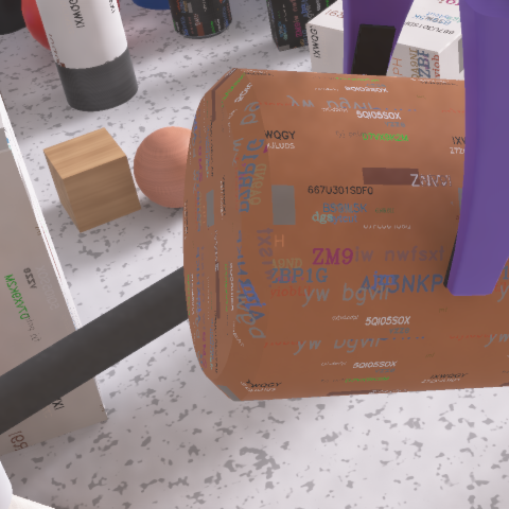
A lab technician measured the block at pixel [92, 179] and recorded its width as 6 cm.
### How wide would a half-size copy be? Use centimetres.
It works out to 3 centimeters.

